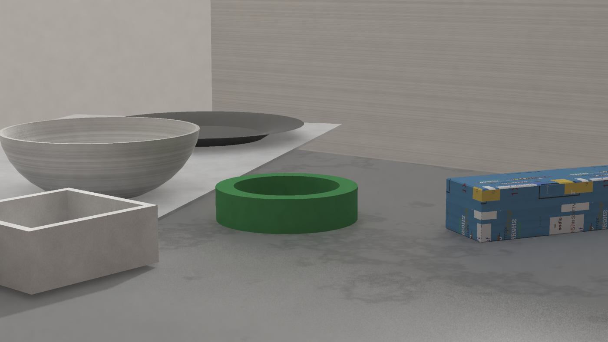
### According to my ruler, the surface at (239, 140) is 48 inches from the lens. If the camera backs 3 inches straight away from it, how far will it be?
51 inches

